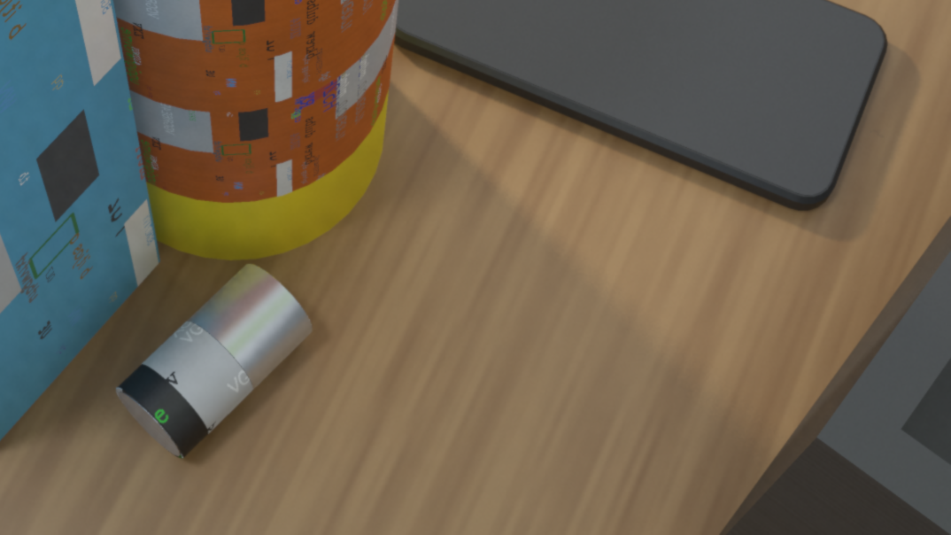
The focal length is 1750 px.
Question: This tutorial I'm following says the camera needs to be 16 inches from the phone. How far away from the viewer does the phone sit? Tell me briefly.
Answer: 20.7 inches.

